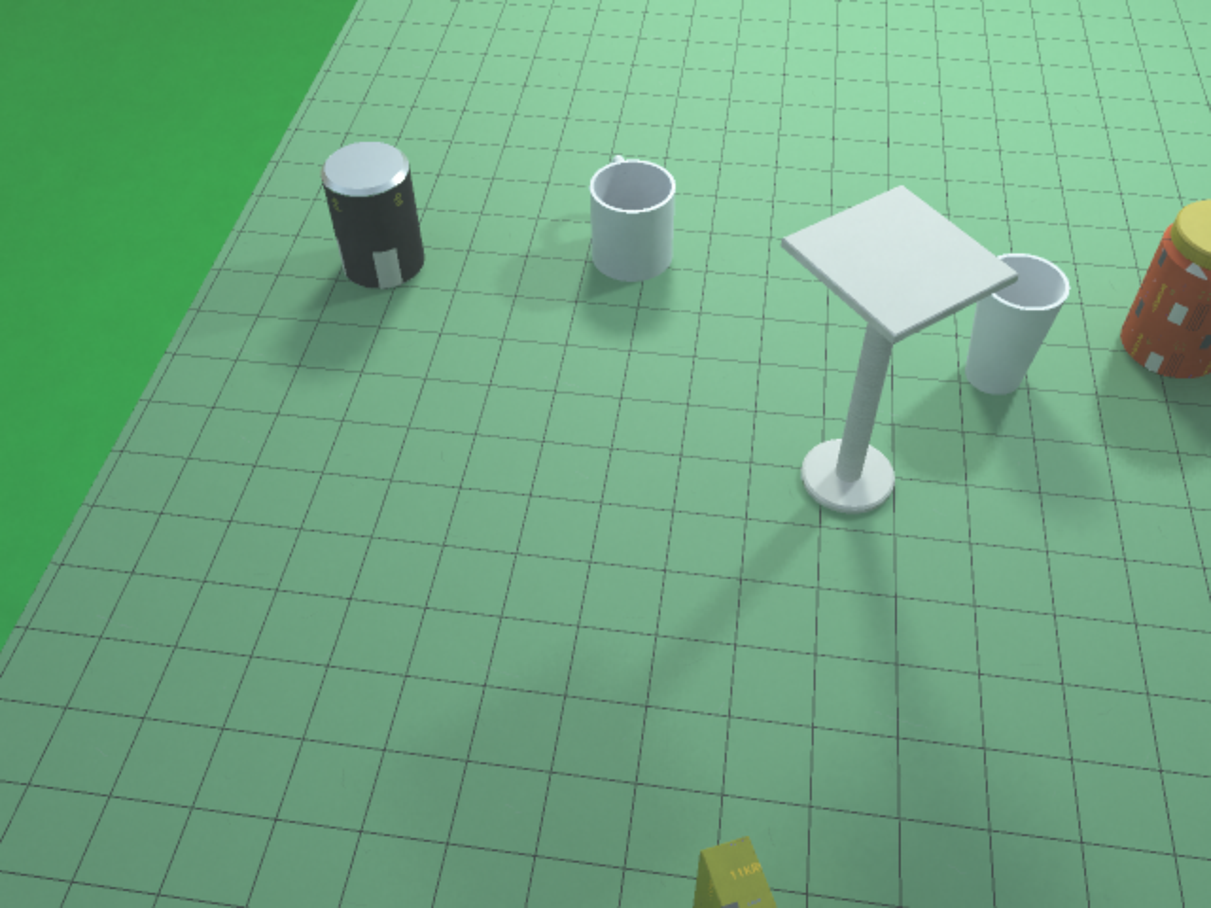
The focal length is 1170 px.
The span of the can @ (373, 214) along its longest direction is 12 cm.
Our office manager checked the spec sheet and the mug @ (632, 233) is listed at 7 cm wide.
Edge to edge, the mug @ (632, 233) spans 7 cm.
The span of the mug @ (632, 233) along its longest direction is 11 cm.
